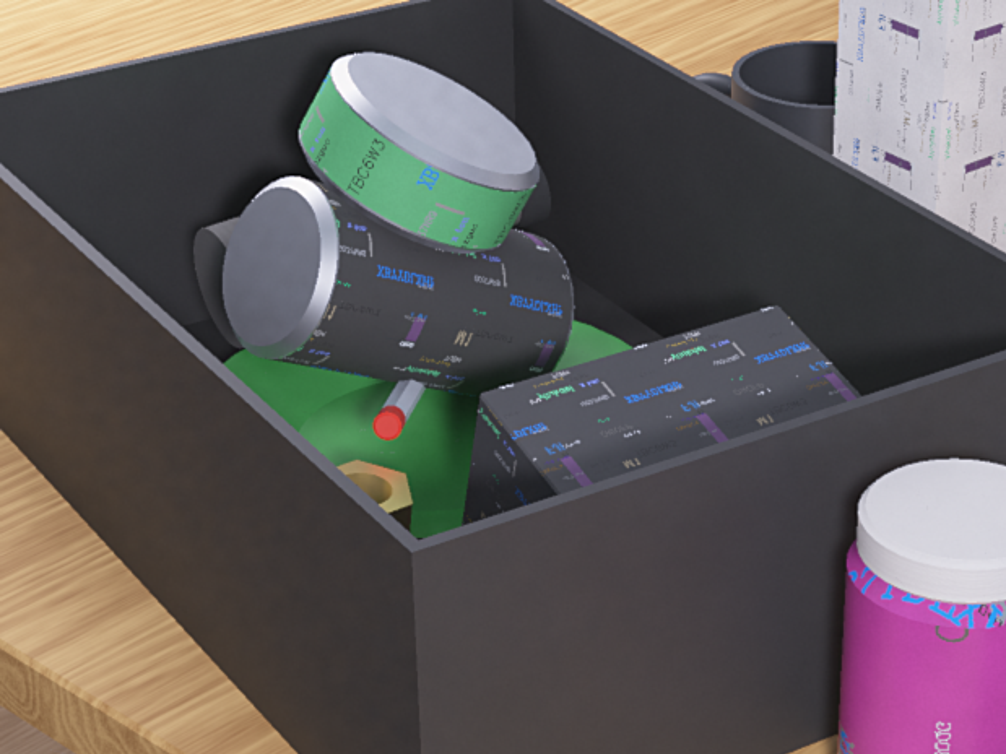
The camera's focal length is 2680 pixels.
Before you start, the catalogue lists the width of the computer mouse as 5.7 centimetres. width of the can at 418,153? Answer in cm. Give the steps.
Distance from the camera ~ 96.3 cm
Edges: (317, 96), (519, 211)
Size in the image = sqrt((519 - 317)**2 + (211 - 96)**2) = 232 px
Real size = distance from the camera * size in the image / focal length = 96.3 * 232 / 2680 = 8.3 cm
